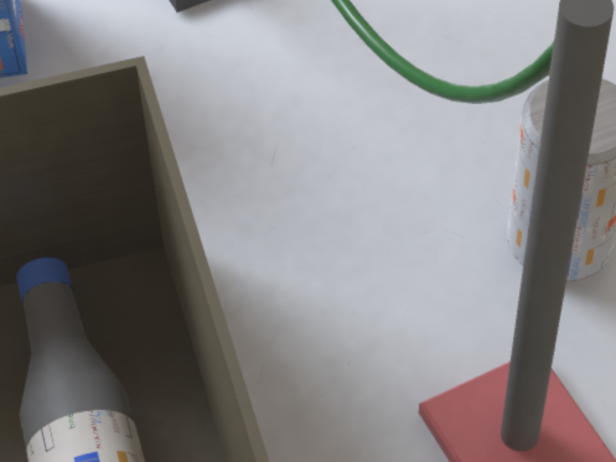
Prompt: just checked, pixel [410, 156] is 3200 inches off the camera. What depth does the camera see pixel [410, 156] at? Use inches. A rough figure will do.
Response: Roughly 43 inches. The 3200 inches figure must have the wrong number or unit.

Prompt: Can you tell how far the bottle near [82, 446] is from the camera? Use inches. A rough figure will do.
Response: 36 inches.

